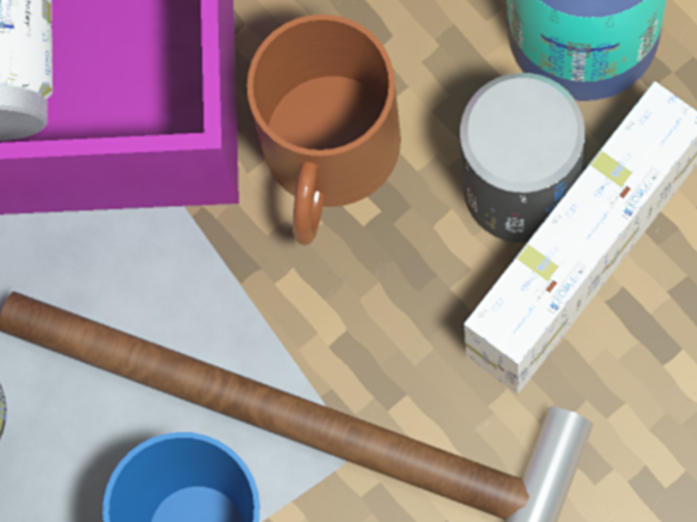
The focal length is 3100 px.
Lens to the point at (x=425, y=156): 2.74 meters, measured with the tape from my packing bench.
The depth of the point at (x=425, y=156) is 2.74 meters.
